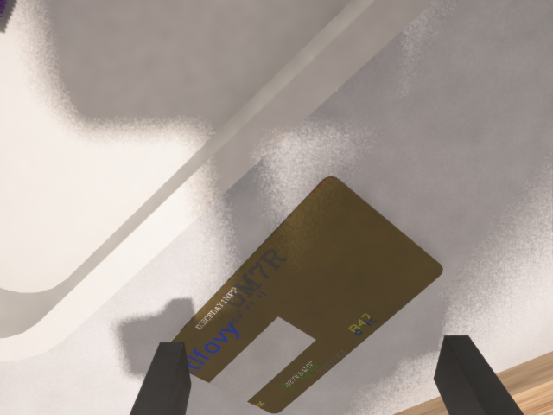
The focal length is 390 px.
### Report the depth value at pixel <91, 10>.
around 3 inches

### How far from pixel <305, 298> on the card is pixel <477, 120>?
around 3 inches

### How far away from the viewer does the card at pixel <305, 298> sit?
around 5 inches

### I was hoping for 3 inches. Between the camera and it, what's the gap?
around 5 inches

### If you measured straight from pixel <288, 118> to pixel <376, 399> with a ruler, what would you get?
around 5 inches

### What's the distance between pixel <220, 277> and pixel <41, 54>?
around 3 inches

